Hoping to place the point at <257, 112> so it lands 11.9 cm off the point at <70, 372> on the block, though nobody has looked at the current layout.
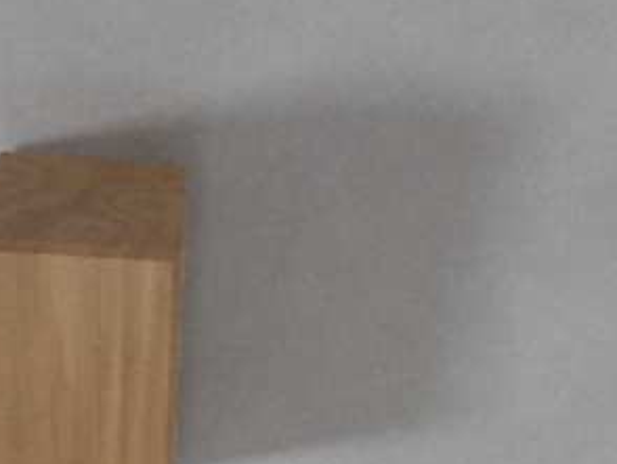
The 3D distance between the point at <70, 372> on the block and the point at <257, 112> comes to 6.3 cm.
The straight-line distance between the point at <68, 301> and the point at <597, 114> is 11.4 cm.
